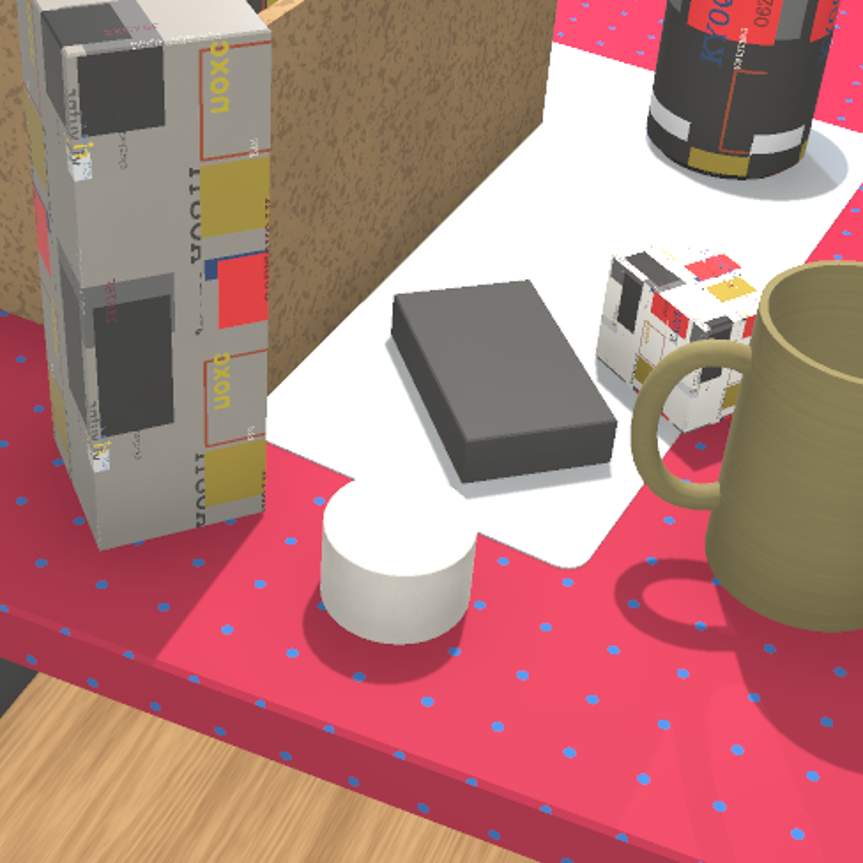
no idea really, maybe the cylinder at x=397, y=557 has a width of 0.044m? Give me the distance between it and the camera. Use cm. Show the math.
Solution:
Actual size ≈ 5.2 cm
Endpoints: (323, 554), (473, 561)
Apparent size = √((473 − 323)² + (561 − 554)²) = 150 px
Focal length ≈ 1600 px
Distance from the camera = focal length × actual size / apparent size = 1600 × 5.2 / 150 = 55.5 cm
